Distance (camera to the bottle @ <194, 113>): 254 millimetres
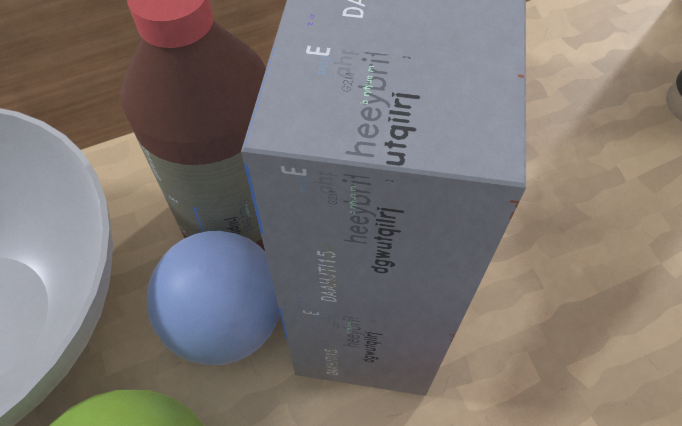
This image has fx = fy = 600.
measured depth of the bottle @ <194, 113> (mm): 254
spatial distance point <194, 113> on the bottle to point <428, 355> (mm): 146
